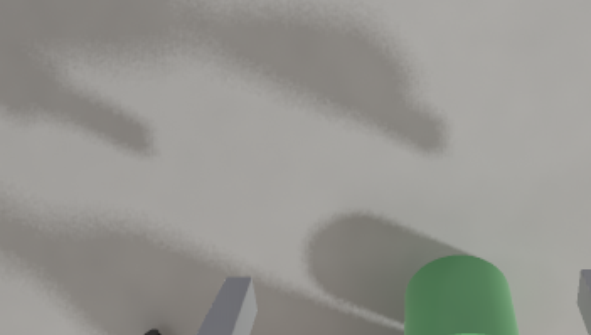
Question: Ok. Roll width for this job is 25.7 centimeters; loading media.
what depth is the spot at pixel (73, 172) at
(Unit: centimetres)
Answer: It's 25.2 cm away.

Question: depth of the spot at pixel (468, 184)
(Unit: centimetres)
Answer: Looks like 22.8 cm.

